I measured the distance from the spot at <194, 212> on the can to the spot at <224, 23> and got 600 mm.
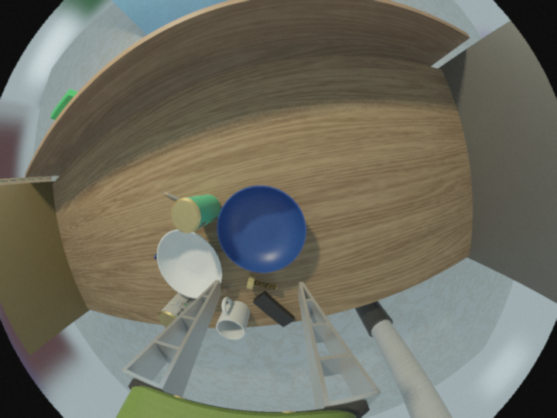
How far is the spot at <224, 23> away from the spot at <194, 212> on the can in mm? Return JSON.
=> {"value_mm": 600}
